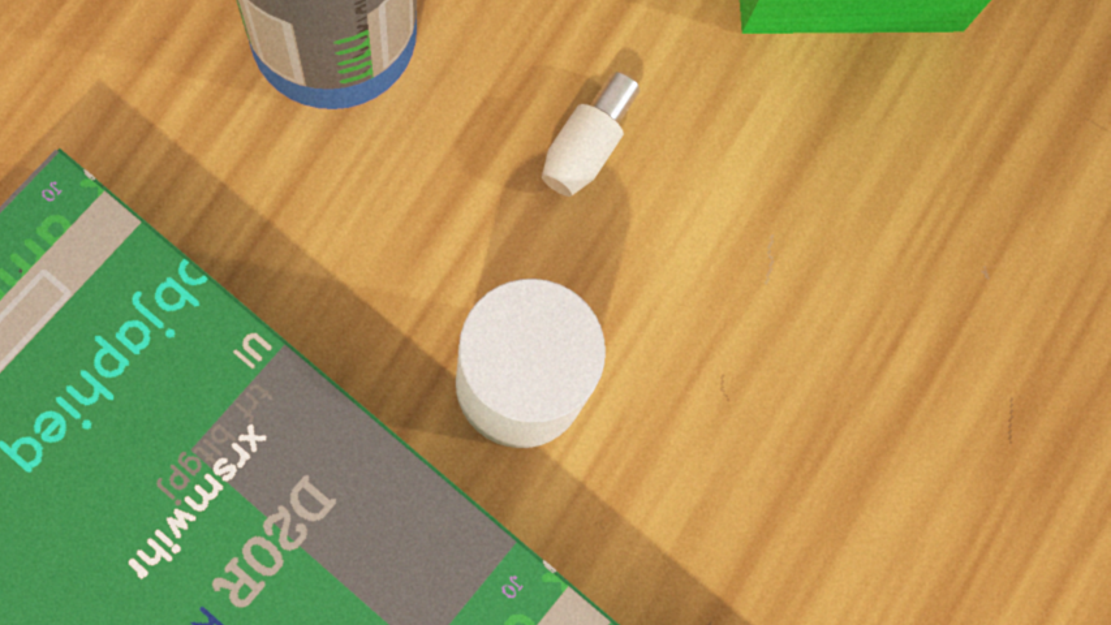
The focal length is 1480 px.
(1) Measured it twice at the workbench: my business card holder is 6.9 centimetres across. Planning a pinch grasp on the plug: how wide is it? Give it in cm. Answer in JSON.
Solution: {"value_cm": 1.4}
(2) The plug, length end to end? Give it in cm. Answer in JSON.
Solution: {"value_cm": 3.6}
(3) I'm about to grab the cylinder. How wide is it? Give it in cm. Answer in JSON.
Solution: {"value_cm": 3.1}
